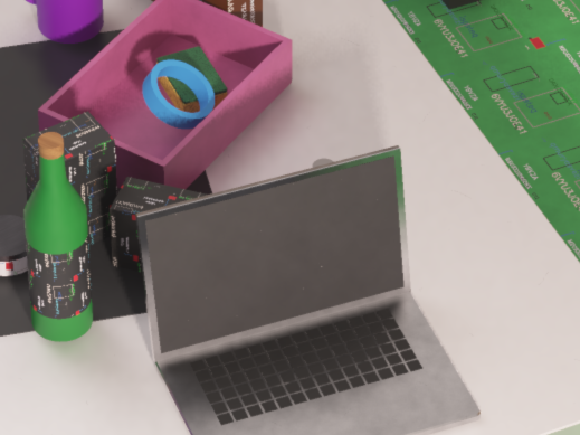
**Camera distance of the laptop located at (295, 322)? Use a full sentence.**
Along the camera's viewing axis, the laptop located at (295, 322) is 4.01 meters out.

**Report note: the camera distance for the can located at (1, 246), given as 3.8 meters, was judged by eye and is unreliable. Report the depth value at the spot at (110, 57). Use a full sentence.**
Along the camera's viewing axis, the spot at (110, 57) is 4.3 meters out.

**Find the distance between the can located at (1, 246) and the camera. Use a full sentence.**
The camera sees the can located at (1, 246) at a depth of 4.07 meters.

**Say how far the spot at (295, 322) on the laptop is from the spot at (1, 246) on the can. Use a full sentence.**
Between the spot at (295, 322) on the laptop and the spot at (1, 246) on the can, the distance is 0.39 meters.

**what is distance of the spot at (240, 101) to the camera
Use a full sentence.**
Seen from the camera, the spot at (240, 101) lies at a depth of 4.24 meters.

